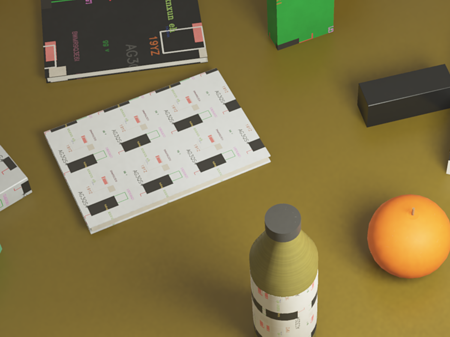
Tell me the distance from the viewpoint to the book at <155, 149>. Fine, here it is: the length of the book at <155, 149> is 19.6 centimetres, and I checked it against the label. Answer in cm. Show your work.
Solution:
True size: about 19.6 cm, as given
Edges: (67, 183), (243, 112)
Apparent size = sqrt((243 - 67)^2 + (183 - 112)^2) = 190 px
Focal length: about 1140 px
Depth = focal length * true size / apparent size = 1140 * 19.6 / 190 = 117.6 cm
